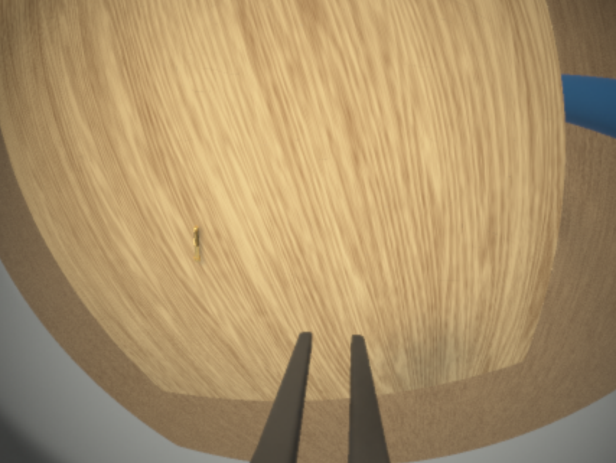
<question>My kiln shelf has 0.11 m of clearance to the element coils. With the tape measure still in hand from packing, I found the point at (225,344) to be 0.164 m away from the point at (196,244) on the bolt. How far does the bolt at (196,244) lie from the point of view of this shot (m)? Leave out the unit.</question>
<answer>0.264</answer>
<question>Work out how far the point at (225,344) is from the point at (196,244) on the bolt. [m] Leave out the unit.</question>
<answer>0.164</answer>
